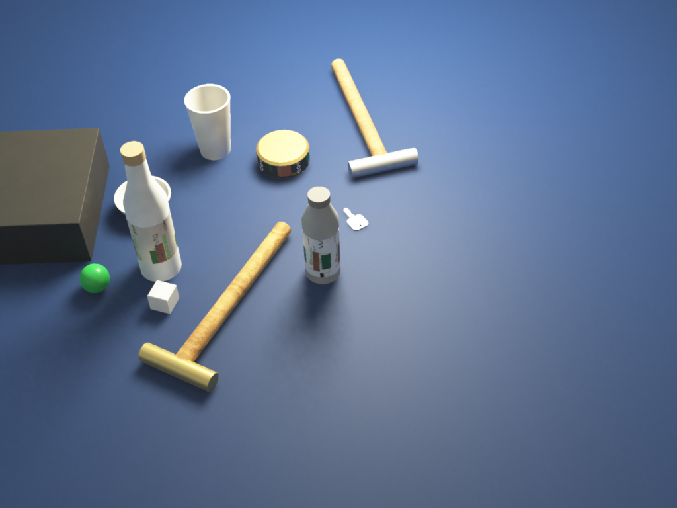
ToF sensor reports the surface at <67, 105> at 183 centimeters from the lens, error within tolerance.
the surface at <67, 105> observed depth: 183 centimeters.
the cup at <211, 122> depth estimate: 164 centimeters.
